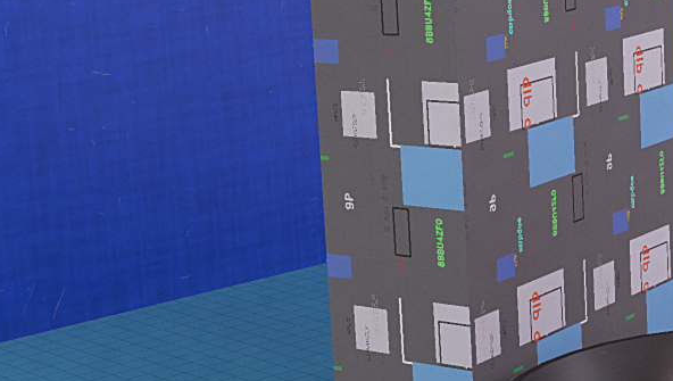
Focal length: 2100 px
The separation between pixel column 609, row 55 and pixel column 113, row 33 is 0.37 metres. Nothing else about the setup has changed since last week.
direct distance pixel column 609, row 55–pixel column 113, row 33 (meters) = 0.37
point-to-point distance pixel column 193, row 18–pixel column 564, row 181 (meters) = 0.391
